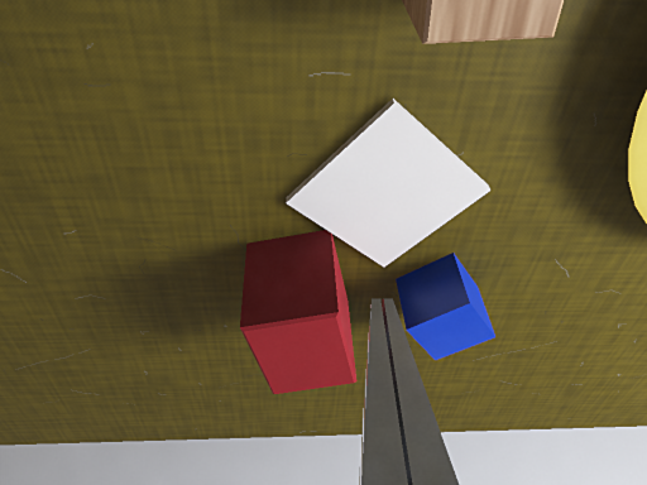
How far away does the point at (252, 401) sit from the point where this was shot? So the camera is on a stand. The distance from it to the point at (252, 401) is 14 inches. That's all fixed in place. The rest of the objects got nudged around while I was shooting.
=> 14 inches.
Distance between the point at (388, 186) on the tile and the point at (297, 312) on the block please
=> 2.7 inches.
